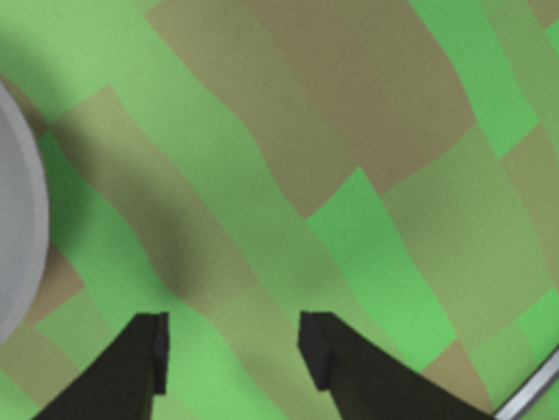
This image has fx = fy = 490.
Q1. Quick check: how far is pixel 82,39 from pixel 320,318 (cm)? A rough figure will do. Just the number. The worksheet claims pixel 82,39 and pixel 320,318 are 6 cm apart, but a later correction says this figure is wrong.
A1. 9

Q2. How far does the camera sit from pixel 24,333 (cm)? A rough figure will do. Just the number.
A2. 12

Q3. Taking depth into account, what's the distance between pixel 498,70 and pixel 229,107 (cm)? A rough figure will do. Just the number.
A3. 8

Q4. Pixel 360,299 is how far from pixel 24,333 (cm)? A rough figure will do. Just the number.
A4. 10

